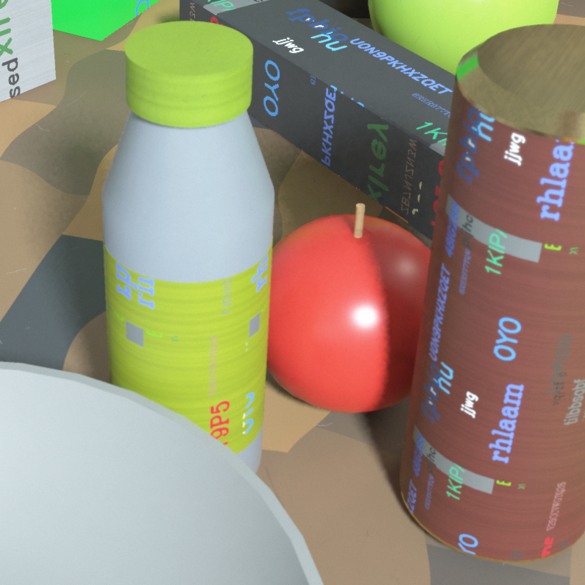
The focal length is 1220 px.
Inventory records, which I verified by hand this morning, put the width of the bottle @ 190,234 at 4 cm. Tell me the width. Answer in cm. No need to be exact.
4 cm
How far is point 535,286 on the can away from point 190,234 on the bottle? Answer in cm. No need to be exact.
8 cm
